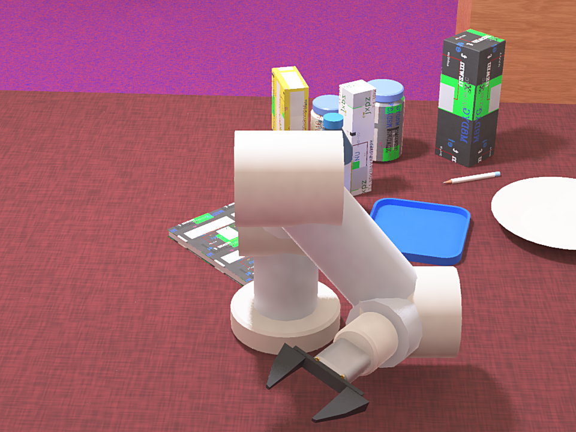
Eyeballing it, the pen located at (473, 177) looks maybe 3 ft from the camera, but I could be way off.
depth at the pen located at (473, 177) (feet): 6
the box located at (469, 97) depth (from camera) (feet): 6
